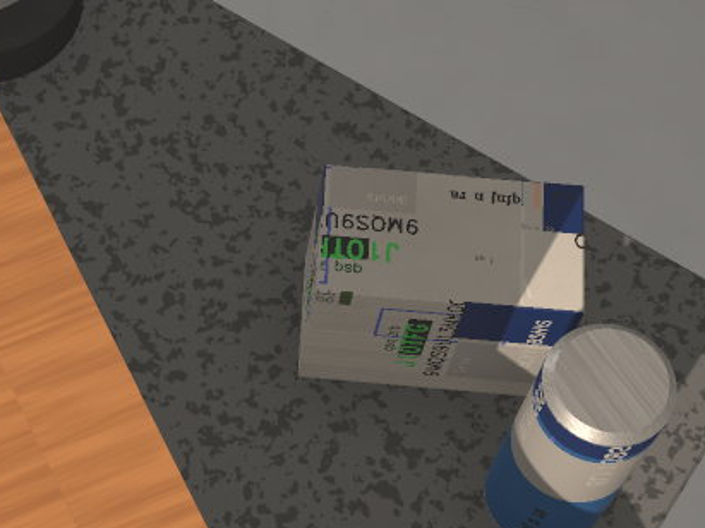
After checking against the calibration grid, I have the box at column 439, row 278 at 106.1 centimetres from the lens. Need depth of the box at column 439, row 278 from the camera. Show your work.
Depth = 106.1 cm (your figure)
There's nothing to calculate: the depth is 106.1 cm.
